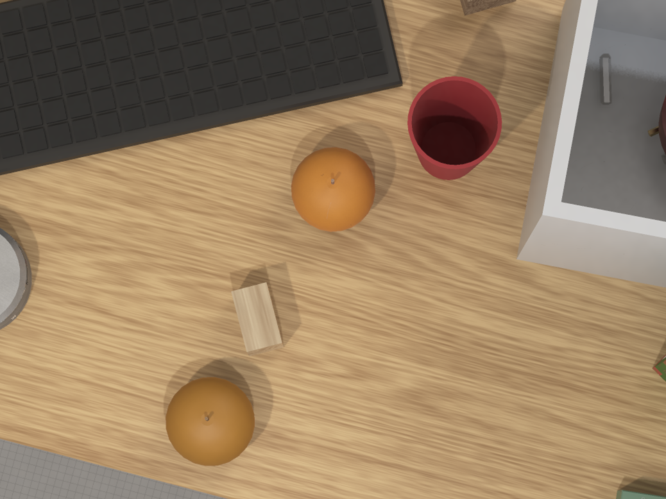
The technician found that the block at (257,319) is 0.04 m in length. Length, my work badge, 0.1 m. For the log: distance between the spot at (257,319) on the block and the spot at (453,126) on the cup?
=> 0.17 m
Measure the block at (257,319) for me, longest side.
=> 0.04 m
